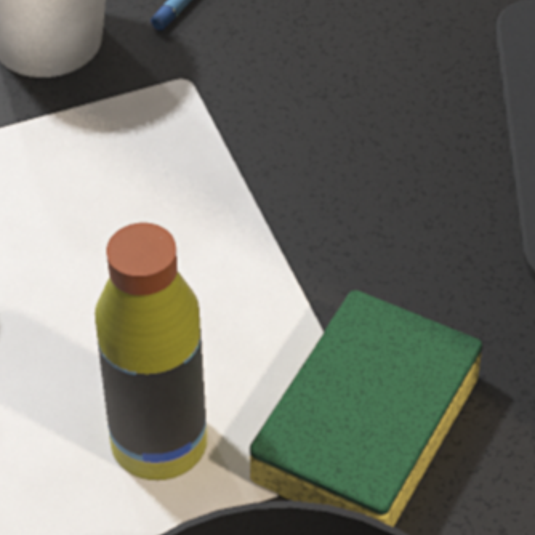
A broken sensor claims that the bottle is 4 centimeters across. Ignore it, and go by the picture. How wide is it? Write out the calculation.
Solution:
Depth ~ 79.5 cm
Endpoints: (100, 354), (202, 348)
Size in the image = sqrt((202 - 100)**2 + (354 - 348)**2) = 102 px
Focal length ~ 1820 px
Physical size = depth * size in the image / focal length = 79.5 * 102 / 1820 = 4.5 cm
